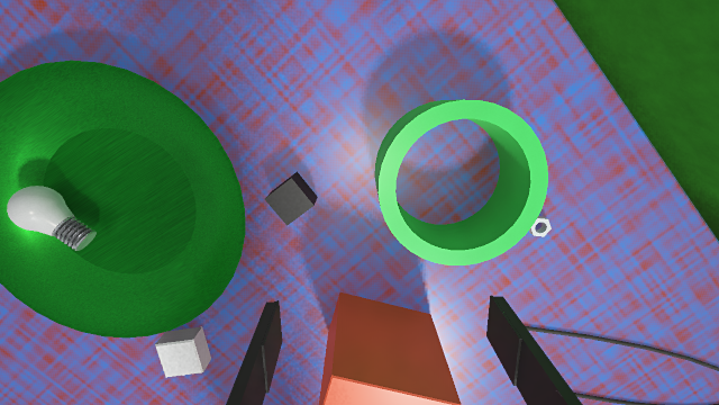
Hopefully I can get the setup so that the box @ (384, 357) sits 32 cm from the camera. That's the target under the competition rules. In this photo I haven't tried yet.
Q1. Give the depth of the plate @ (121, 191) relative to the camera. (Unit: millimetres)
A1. 258mm

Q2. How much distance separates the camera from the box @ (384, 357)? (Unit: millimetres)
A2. 223mm

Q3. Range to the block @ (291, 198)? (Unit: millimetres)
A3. 241mm

